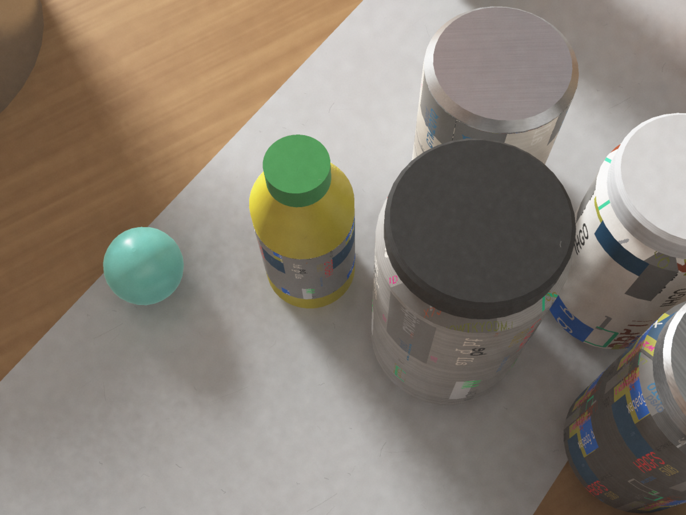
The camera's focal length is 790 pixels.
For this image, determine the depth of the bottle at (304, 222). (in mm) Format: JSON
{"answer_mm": 364}
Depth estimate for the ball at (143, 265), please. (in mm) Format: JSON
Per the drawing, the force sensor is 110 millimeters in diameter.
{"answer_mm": 415}
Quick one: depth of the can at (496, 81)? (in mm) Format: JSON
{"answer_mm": 374}
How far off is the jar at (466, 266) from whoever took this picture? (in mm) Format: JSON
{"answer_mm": 298}
